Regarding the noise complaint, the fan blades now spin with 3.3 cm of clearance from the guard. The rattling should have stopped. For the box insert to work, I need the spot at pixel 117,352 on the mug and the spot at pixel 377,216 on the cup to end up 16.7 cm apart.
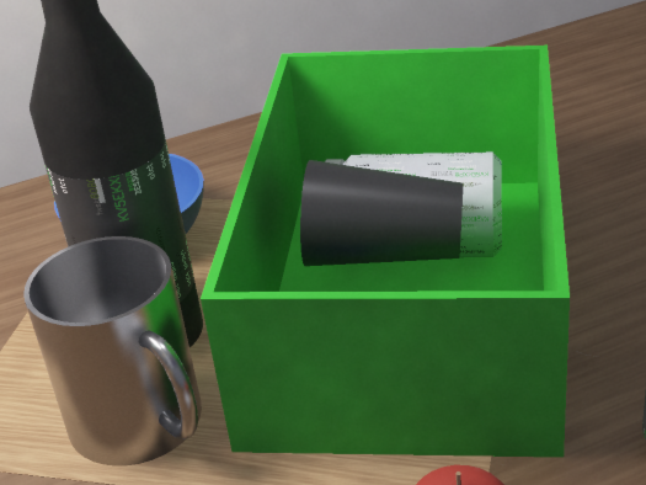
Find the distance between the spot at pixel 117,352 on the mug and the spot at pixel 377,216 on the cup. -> 18.9 cm.
